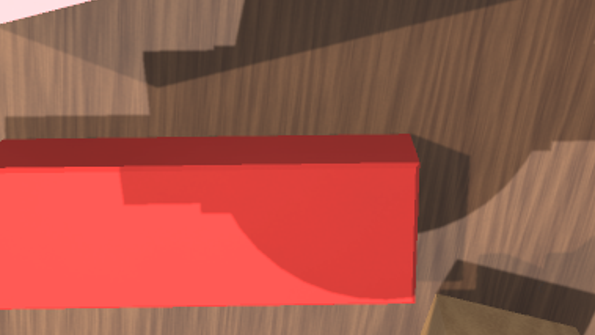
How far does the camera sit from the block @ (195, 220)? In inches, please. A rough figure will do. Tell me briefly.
6in or so.
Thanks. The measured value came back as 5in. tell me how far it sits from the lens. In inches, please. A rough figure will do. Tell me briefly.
It's 5in.
